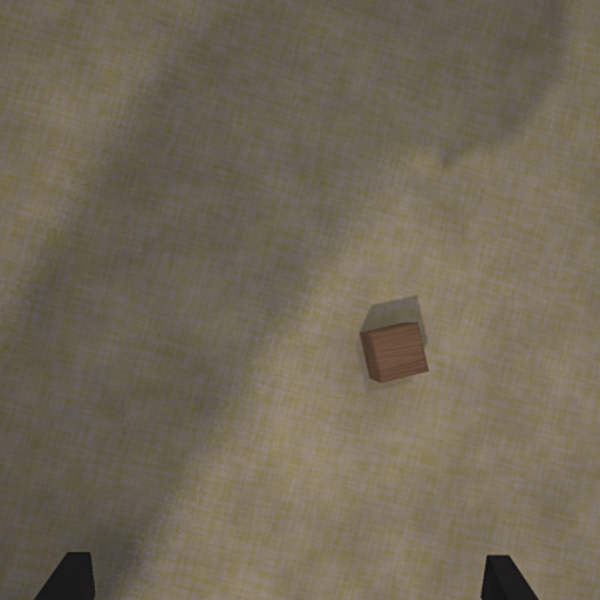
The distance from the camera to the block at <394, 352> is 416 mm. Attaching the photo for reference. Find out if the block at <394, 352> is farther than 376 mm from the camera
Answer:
Yes
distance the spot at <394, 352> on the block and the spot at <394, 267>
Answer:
~84 mm
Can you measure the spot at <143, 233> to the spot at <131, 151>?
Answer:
~70 mm
